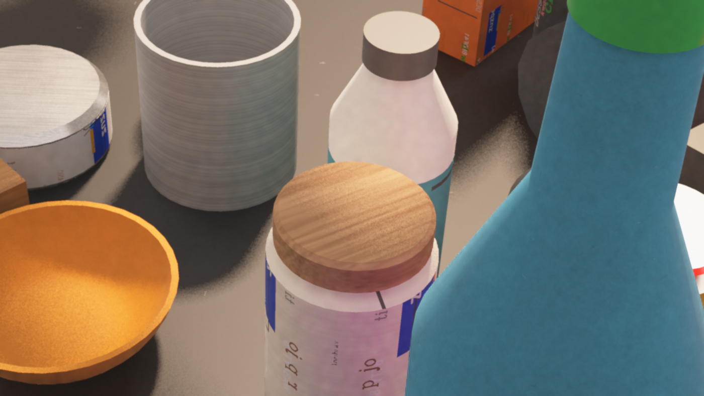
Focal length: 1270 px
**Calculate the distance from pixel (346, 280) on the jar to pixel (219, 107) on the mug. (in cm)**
About 16.7 centimetres.

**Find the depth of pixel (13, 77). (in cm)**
It's 64.4 centimetres away.

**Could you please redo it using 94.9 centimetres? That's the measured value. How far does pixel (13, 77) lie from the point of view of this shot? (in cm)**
The stated value is 94.9 centimetres.

